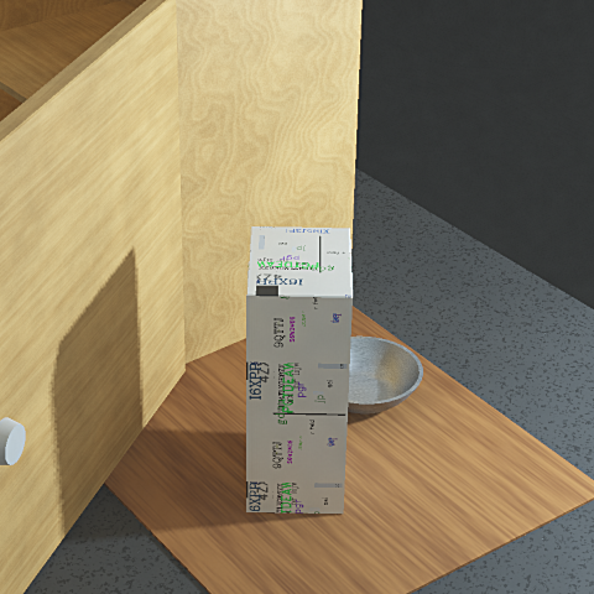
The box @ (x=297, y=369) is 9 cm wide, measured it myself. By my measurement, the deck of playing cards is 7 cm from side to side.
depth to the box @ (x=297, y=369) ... 136 cm.
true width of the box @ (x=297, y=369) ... 9 cm.
